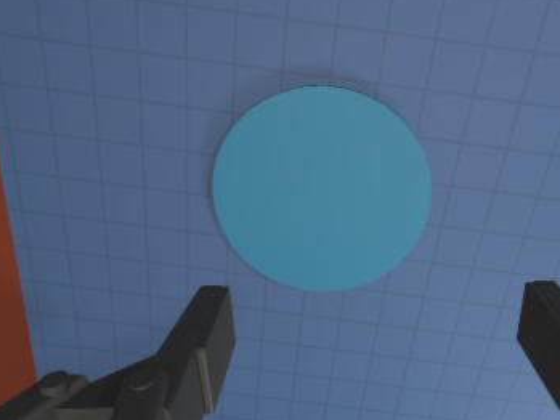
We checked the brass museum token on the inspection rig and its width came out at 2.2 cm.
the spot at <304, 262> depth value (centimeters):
22.6
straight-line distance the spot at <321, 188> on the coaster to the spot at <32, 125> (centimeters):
13.3
